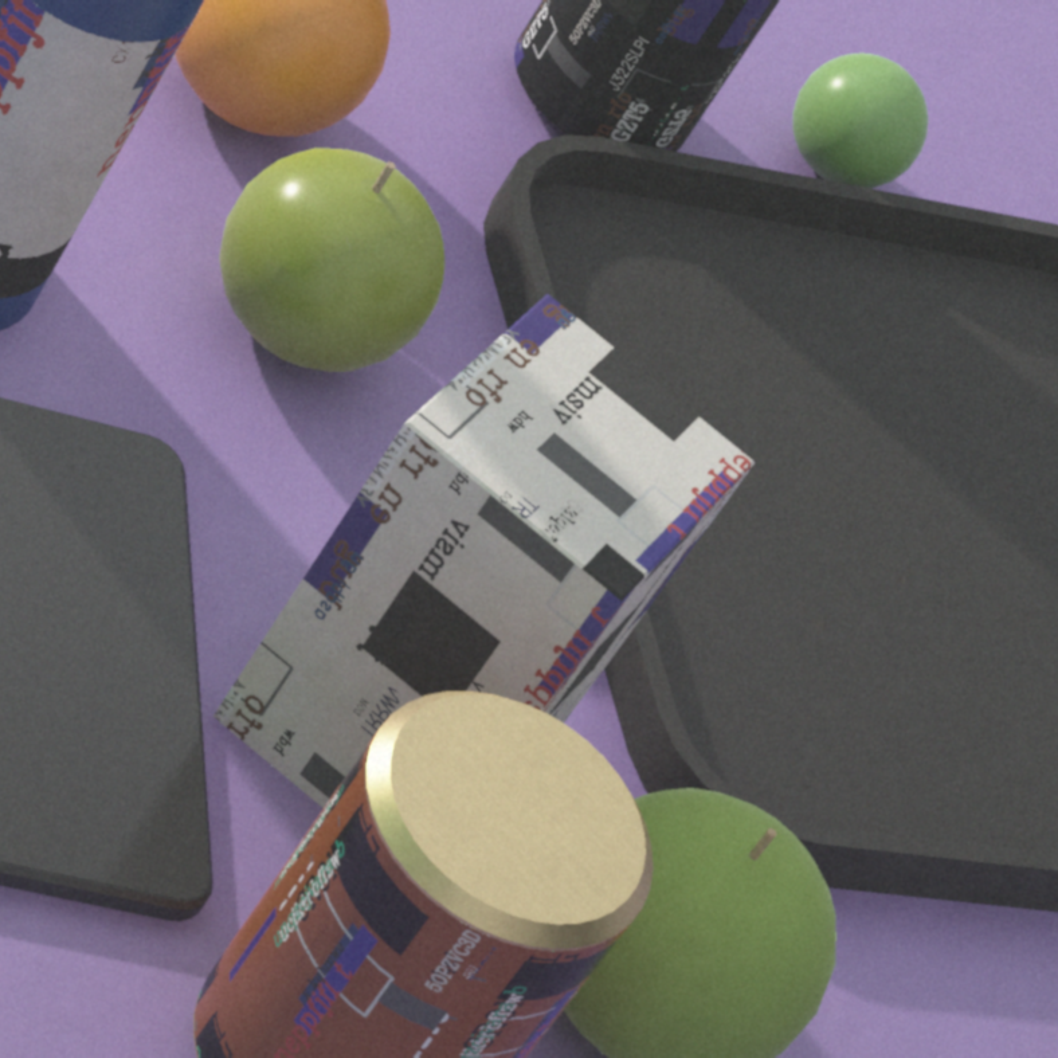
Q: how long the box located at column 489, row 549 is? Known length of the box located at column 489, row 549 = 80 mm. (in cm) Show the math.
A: True size ≈ 8.0 cm, as given
Answer: 8.0 cm
